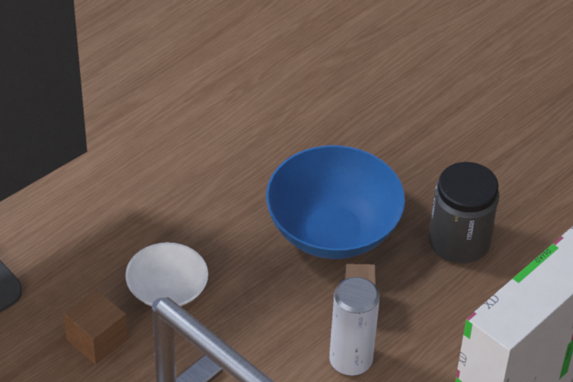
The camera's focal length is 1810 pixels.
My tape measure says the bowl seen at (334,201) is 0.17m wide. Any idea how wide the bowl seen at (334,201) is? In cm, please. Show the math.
Physical size ≈ 17.0 cm (given)
So the width is 17.0 cm.
